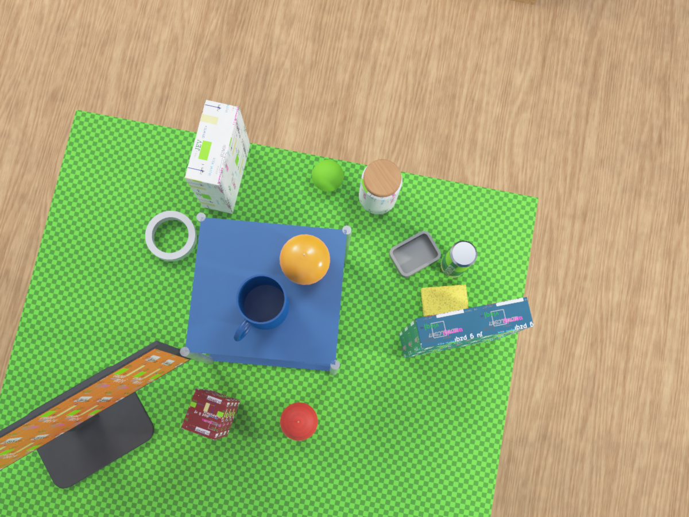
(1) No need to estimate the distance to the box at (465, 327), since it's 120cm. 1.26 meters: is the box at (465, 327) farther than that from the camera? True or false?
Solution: False
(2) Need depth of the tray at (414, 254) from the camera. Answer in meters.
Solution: 1.49
